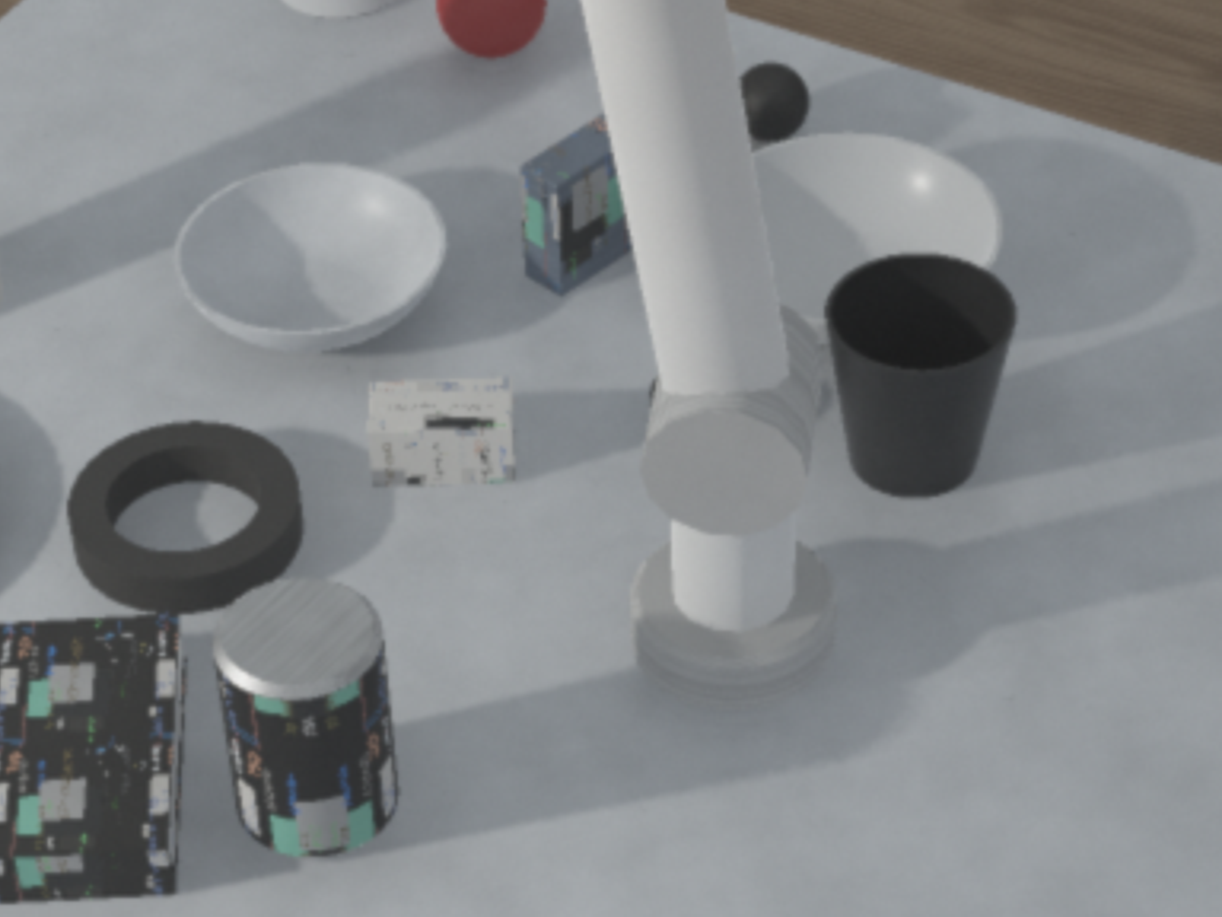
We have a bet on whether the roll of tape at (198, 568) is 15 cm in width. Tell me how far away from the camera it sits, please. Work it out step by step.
Physical size ≈ 11.3 cm
Edges: (68, 517), (300, 517)
Size in the image = 300 − 68 = 232 px
Focal length ≈ 3500 px
Depth = focal length × physical size / size in the image = 3500 × 11.3 / 232 = 170.5 cm
